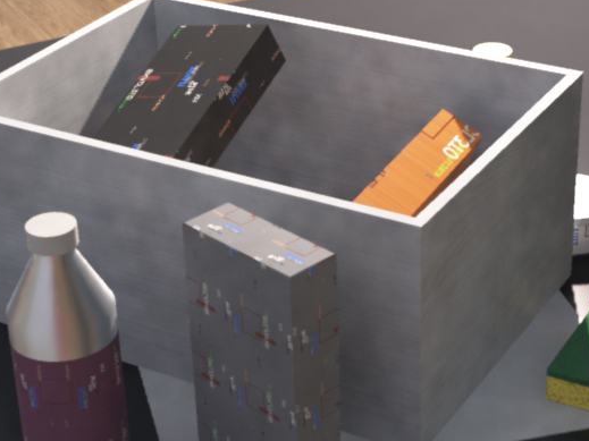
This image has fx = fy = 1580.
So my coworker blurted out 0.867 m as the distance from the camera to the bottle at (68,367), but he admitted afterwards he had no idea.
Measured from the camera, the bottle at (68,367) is 0.937 m away.
